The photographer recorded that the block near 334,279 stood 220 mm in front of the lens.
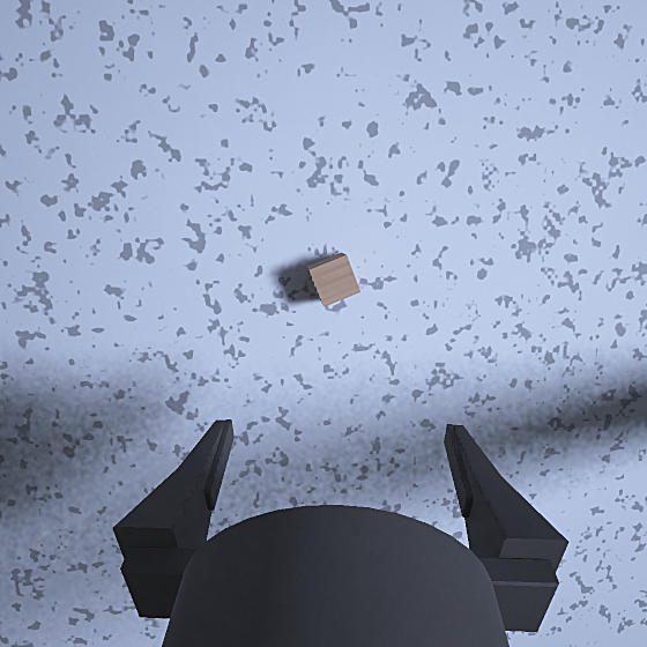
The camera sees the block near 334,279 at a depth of 220 mm.
